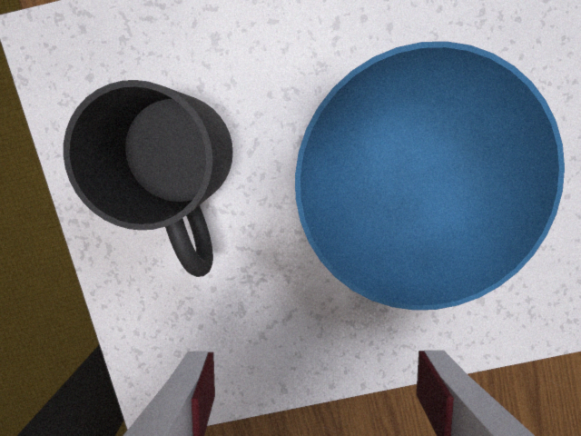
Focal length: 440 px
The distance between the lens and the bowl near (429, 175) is 27.9 cm.
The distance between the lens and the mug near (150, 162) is 27.8 cm.
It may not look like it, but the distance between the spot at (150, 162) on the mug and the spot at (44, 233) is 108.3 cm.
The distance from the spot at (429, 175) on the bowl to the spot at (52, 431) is 44.3 cm.
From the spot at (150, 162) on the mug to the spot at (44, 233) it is 108.3 cm.
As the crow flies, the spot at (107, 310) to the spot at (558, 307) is 30.7 cm.
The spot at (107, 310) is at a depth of 30 cm.
